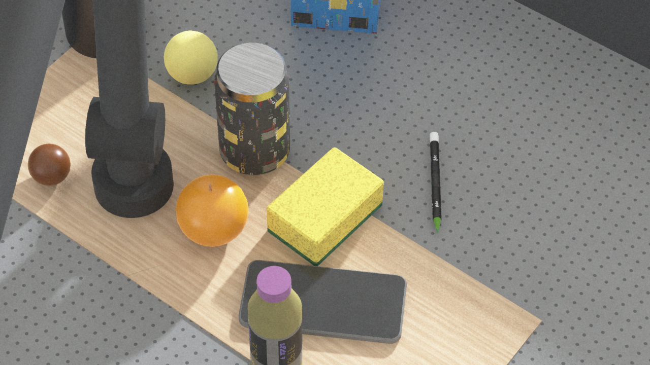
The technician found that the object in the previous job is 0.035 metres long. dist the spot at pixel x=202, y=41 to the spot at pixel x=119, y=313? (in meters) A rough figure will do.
0.3 metres.
